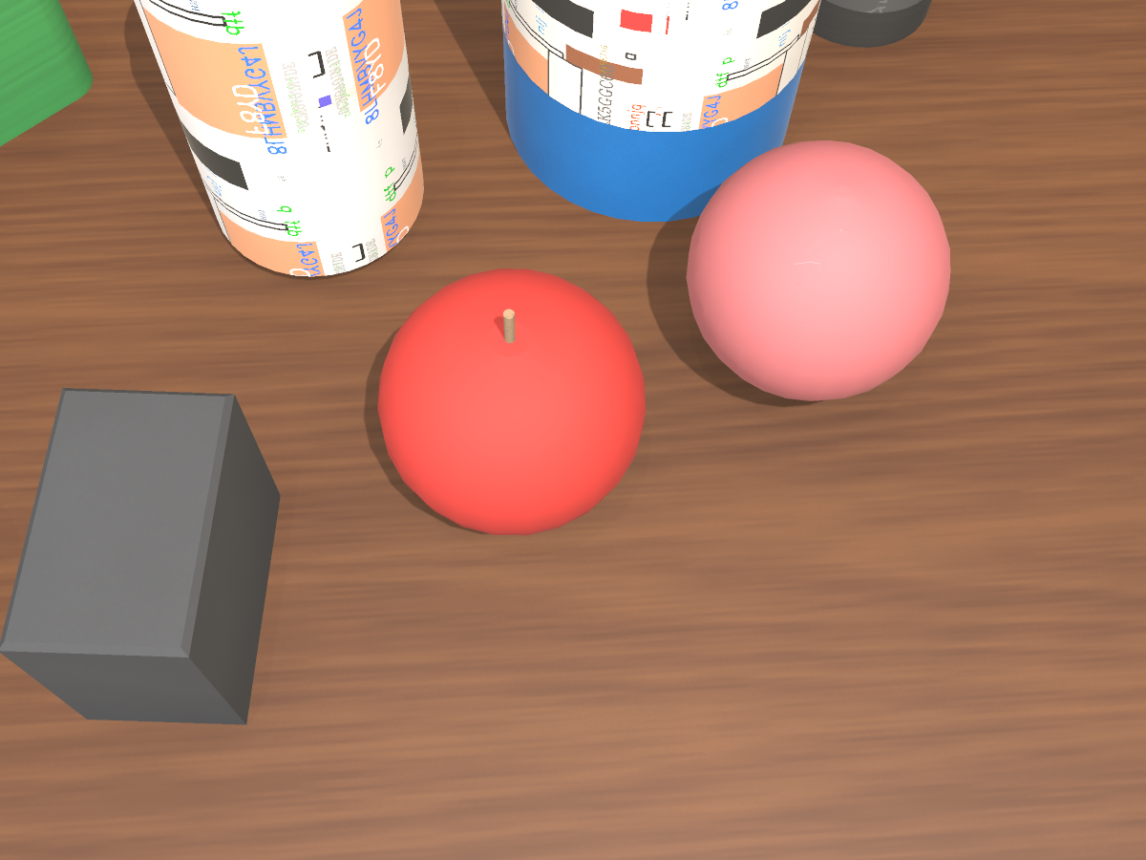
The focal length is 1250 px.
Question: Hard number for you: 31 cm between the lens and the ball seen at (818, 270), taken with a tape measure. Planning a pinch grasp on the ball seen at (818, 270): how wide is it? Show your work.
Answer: Distance = 31.0 cm (as stated)
Edges: (687, 270), (949, 270)
Apparent span = 949 − 687 = 262 px
Physical span = distance × apparent span / focal length = 31.0 × 262 / 1250 = 6.5 cm
